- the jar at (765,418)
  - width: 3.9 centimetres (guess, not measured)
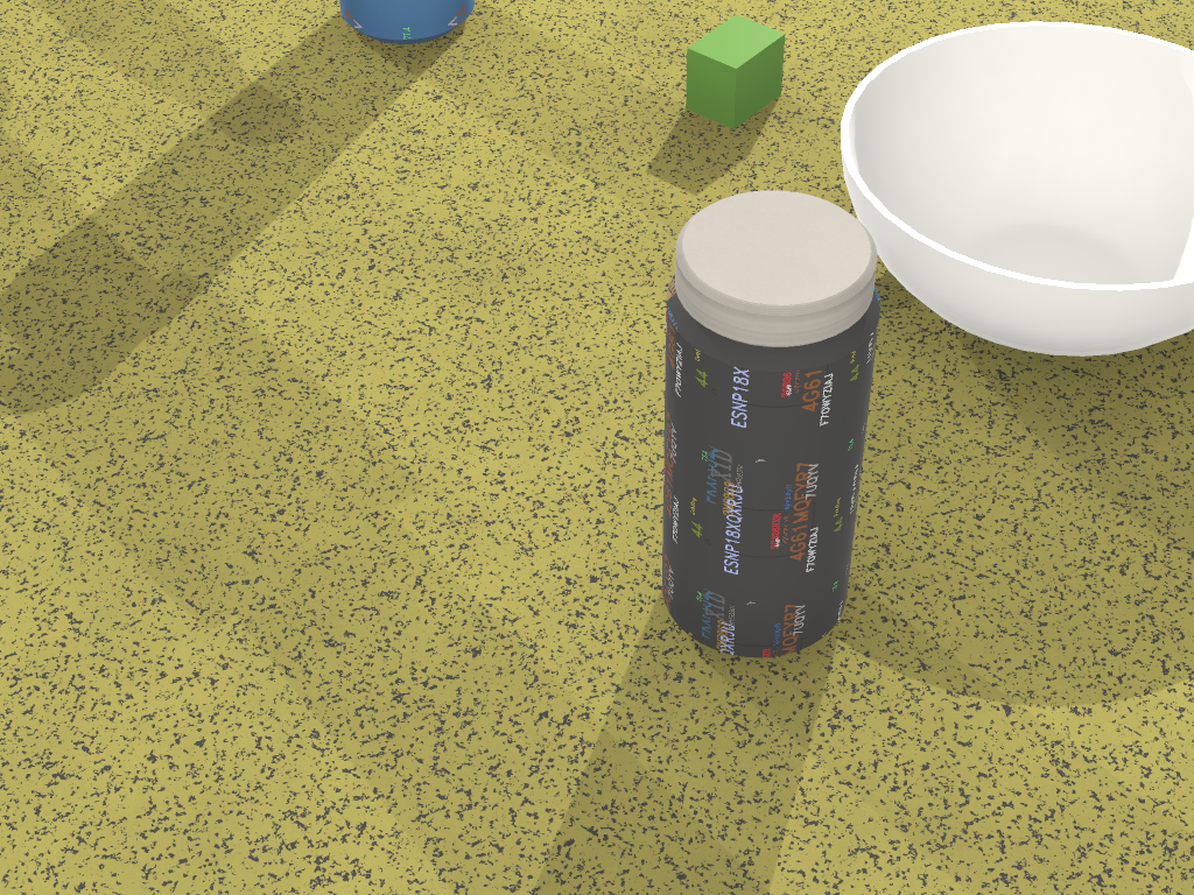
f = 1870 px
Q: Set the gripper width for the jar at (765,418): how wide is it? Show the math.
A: Distance ≈ 55.2 cm
Edge pixels: (665, 422), (866, 425)
Size in the image = √((866 - 665)² + (425 - 422)²) = 201 px
Physical size = distance × size in the image / focal length = 55.2 × 201 / 1870 = 5.9 cm
